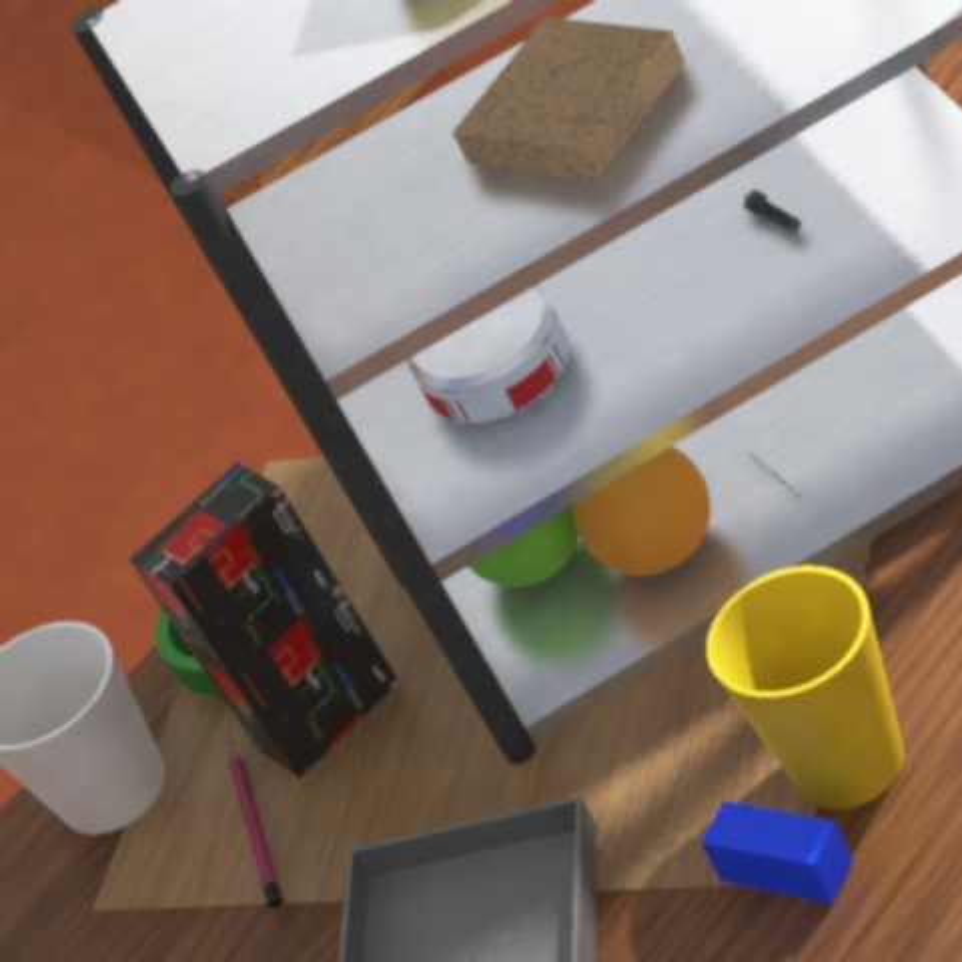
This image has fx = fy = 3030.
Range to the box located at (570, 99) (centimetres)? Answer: ~155cm
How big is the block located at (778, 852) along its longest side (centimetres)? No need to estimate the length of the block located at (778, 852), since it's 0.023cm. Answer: That 0.023cm doesn't fit this picture. I'd estimate 7cm.
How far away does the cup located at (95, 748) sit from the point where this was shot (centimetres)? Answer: ~168cm
